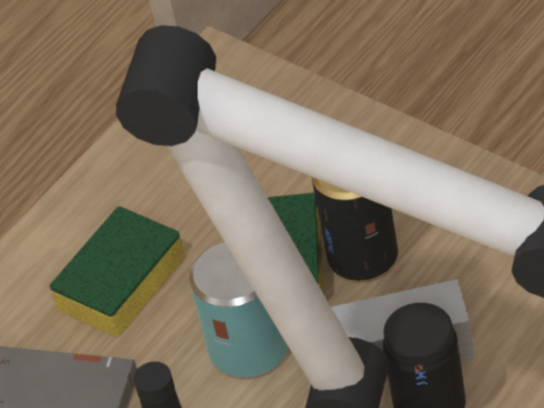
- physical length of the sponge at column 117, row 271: 12 cm
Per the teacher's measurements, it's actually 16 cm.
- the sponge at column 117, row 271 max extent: 16 cm
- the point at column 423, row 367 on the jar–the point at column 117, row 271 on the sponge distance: 47 cm
